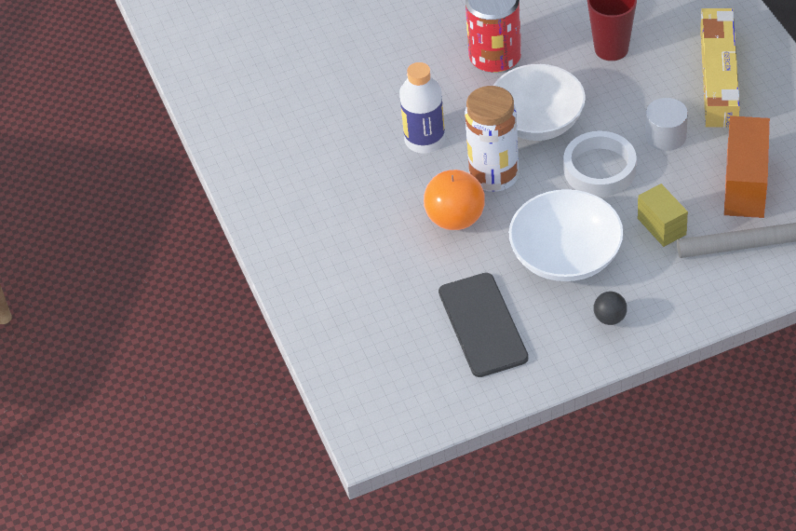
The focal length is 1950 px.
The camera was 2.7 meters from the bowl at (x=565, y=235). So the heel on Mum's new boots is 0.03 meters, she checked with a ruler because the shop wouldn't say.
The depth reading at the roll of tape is 2.8 meters.
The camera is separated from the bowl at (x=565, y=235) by 2.7 meters.
